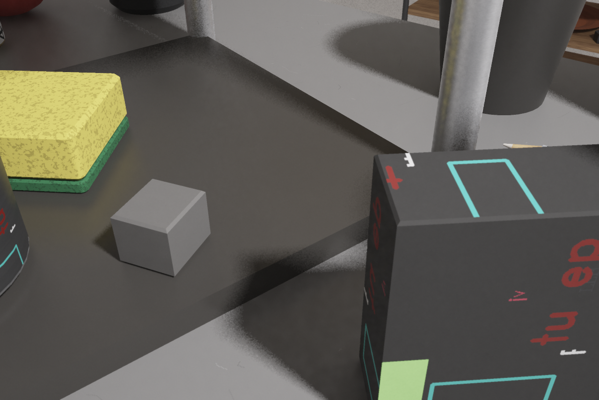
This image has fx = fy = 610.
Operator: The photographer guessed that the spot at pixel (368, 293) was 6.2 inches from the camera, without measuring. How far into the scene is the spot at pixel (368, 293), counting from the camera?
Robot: approximately 6.9 inches
